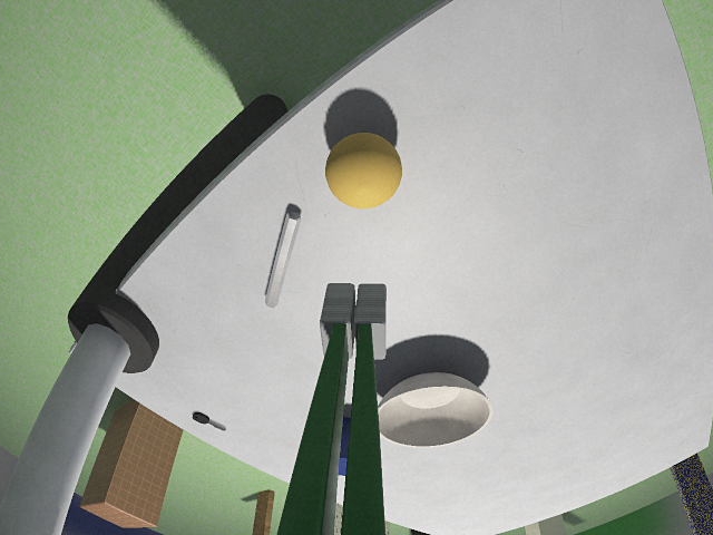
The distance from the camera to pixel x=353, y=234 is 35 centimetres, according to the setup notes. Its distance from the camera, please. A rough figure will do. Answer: 35 centimetres
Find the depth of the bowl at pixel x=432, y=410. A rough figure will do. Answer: approximately 51 centimetres
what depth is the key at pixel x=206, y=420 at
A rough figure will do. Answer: approximately 56 centimetres
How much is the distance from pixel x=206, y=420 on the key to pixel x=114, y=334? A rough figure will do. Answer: approximately 22 centimetres
